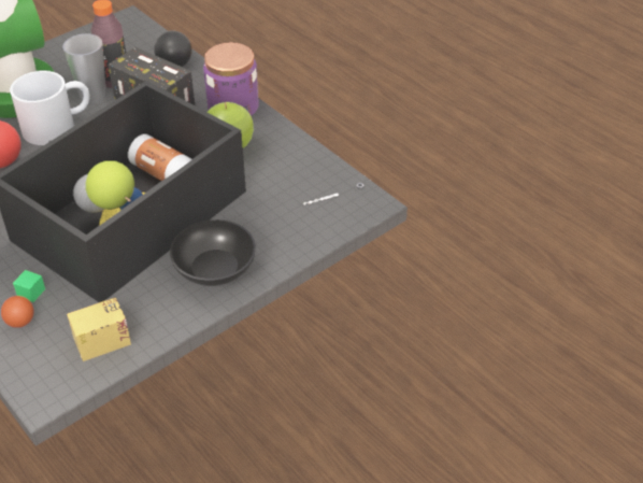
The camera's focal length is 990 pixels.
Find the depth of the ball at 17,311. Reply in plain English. About 1.3 m from the camera.
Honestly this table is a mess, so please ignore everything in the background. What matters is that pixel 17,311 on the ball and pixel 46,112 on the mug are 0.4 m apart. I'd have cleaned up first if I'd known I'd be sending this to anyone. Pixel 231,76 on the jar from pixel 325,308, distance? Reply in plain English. Straight line: 1.01 m.
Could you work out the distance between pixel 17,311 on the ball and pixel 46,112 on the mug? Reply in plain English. 0.4 m
